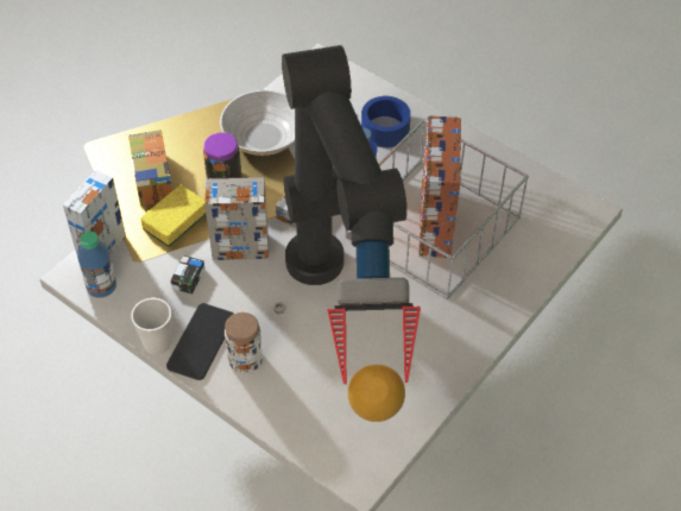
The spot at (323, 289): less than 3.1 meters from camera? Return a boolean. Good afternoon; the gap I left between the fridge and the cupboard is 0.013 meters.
true
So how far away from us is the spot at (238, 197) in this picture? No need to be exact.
The range from the camera to the spot at (238, 197) is 2.1 meters.
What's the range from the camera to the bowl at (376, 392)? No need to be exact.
The bowl at (376, 392) is at a depth of 1.7 meters.
